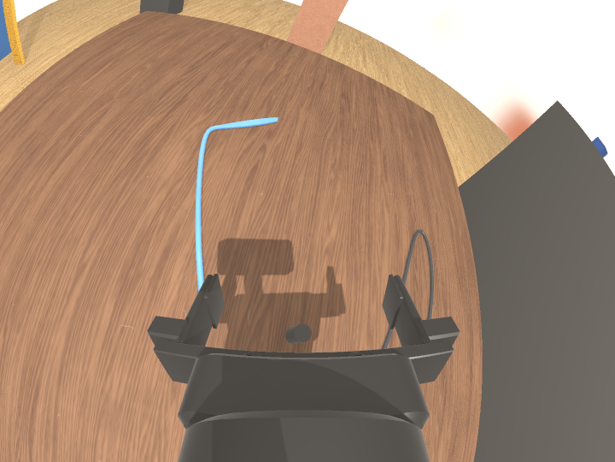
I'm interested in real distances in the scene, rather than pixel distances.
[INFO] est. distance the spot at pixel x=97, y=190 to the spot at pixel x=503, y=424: 84.1 cm
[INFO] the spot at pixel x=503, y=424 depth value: 34.5 cm
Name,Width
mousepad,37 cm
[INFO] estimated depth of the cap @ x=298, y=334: 19 cm
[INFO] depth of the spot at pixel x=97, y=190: 19.6 cm
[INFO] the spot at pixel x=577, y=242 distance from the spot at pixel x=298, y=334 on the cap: 62.8 cm
